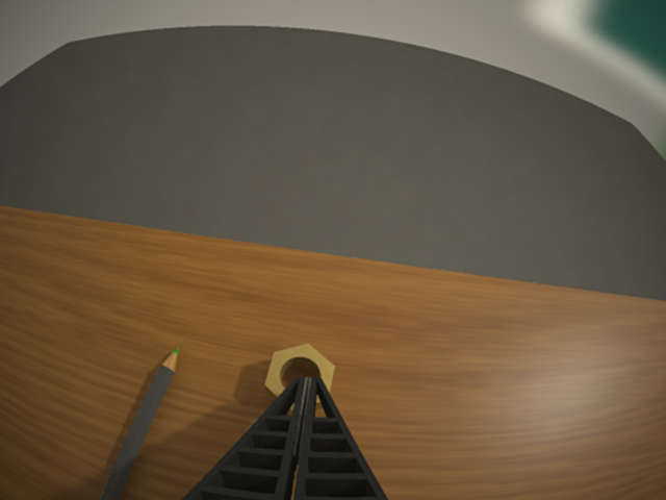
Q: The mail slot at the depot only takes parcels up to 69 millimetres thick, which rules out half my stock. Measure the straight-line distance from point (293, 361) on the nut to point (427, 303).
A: 78 millimetres.
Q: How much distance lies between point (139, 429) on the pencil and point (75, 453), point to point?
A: 40 millimetres.
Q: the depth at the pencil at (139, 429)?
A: 111 millimetres.
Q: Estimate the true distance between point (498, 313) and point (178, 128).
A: 2161 millimetres.
